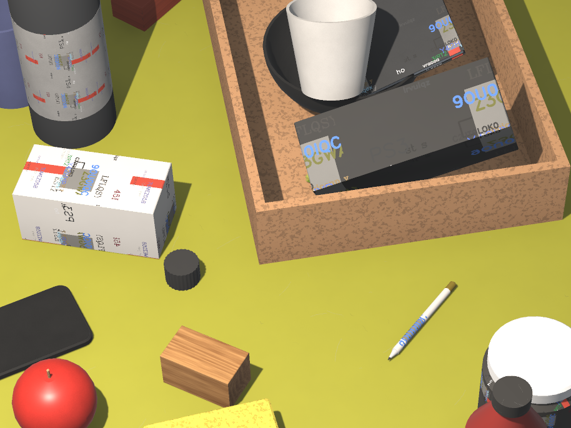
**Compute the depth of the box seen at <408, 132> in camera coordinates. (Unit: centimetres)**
About 152 centimetres from the camera.

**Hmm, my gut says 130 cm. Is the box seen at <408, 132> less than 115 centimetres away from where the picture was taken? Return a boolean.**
false

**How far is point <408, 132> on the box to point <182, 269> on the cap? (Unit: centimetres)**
Roughly 25 centimetres.

